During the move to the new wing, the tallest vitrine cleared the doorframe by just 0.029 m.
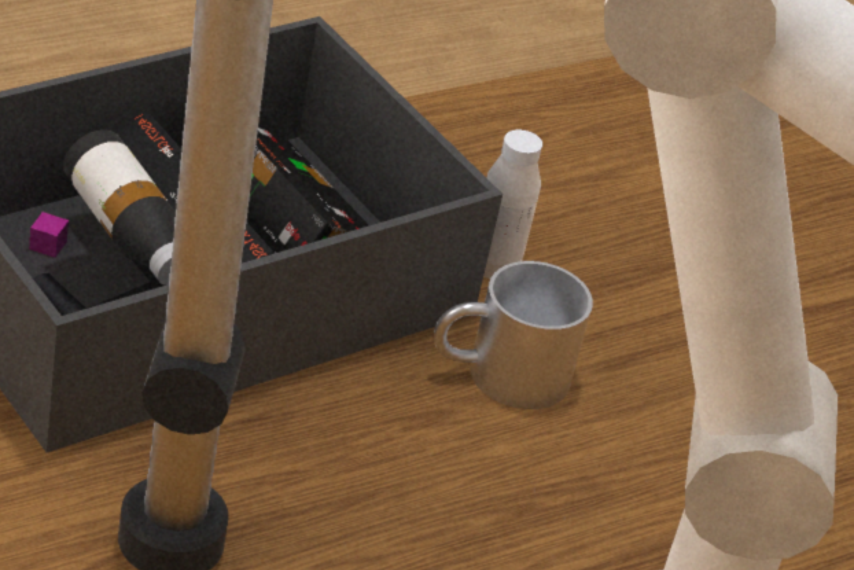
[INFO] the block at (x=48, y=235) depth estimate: 1.8 m.
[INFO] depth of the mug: 1.7 m.
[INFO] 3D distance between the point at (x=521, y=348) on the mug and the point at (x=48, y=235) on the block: 0.4 m.
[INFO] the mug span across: 0.1 m.
